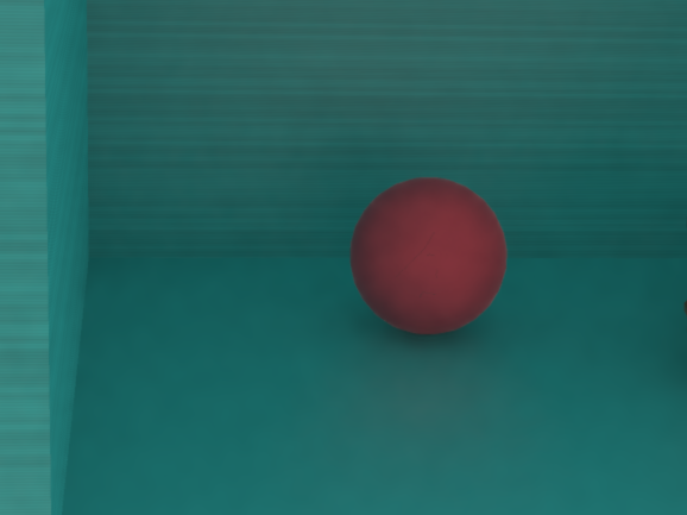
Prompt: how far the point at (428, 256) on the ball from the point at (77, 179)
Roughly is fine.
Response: That's roughly 9 cm.

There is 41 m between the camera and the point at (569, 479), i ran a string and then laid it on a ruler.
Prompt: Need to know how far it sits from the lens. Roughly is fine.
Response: Roughly 41 cm. The 41 m figure must have the wrong number or unit.

